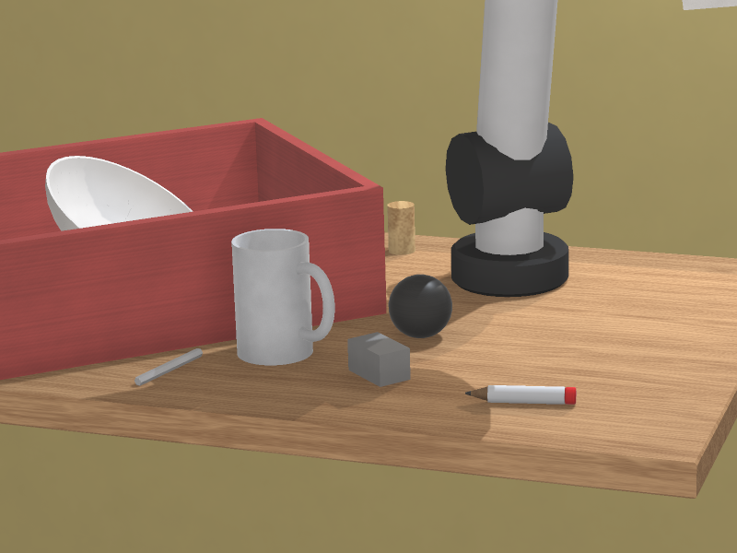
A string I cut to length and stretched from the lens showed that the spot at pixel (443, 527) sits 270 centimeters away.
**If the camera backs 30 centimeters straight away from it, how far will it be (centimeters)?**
300 centimeters

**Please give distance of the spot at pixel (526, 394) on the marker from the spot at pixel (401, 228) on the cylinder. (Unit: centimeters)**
About 43 centimeters

